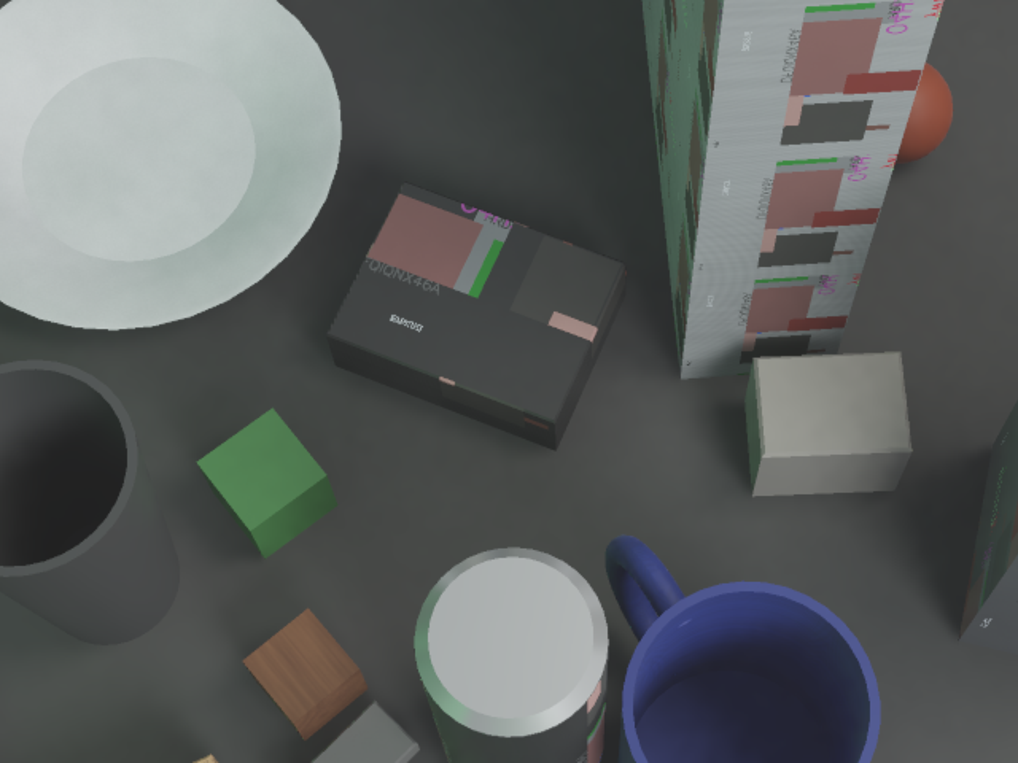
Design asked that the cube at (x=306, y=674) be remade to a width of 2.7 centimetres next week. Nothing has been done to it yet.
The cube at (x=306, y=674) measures 2.8 centimetres across.
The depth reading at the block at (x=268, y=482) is 64.8 centimetres.
